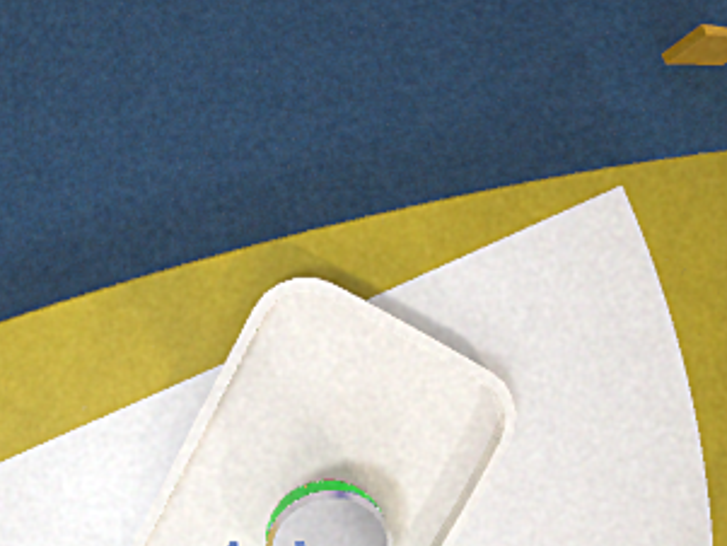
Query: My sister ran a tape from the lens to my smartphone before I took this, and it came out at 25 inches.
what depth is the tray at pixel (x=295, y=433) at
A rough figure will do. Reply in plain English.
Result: Somewhere near 13 inches.
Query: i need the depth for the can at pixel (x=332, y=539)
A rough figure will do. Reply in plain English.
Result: The depth is 12 inches.
